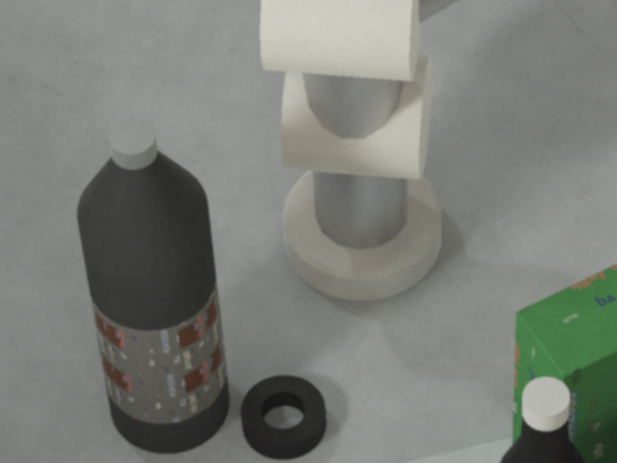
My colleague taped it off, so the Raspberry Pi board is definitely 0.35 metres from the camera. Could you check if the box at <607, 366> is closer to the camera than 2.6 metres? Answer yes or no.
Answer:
yes
